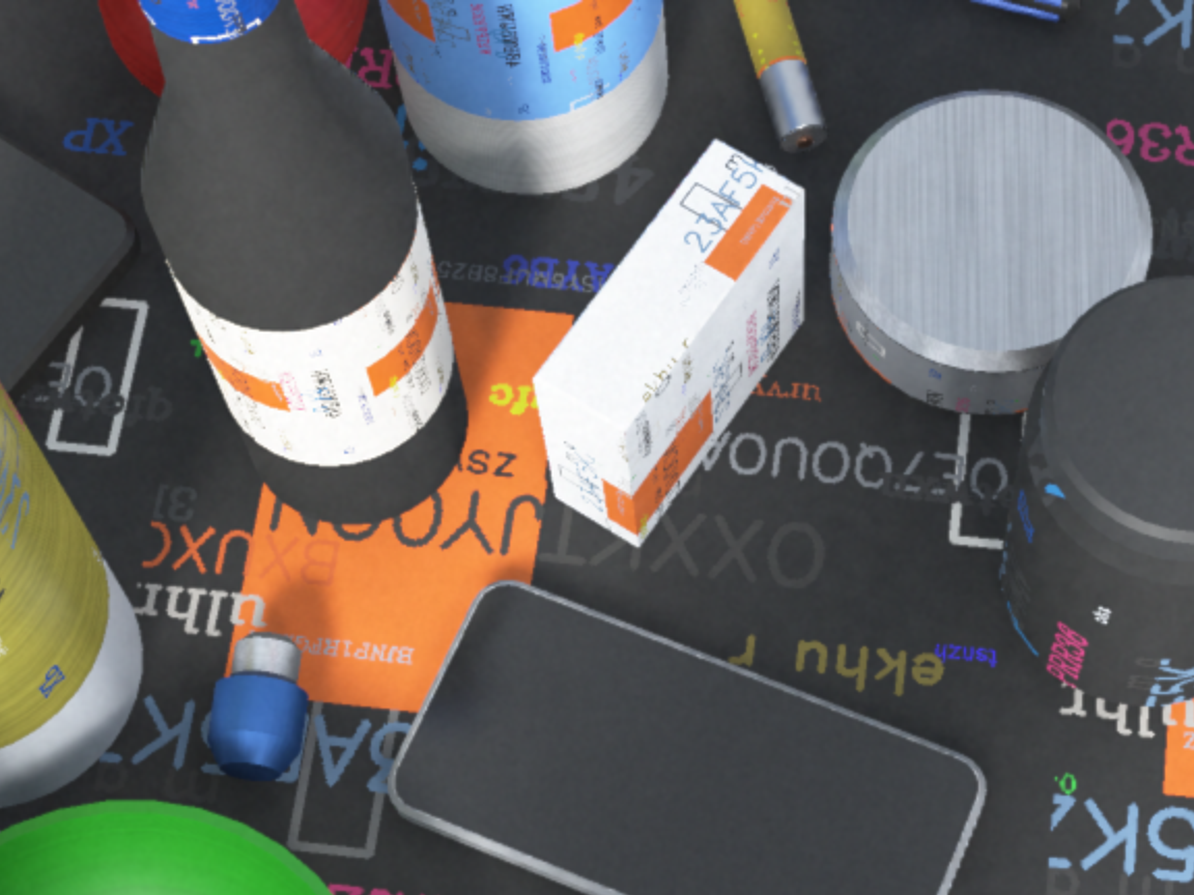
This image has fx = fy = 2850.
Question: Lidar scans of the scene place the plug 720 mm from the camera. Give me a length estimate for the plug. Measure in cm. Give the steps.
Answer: Distance from the camera = 72.0 cm (given)
Edge pixels: (249, 780), (270, 632)
Apparent span = sqrt((270 - 249)^2 + (780 - 632)^2) = 149 px
Real span = distance from the camera * apparent span / focal length = 72.0 * 149 / 2850 = 3.8 cm
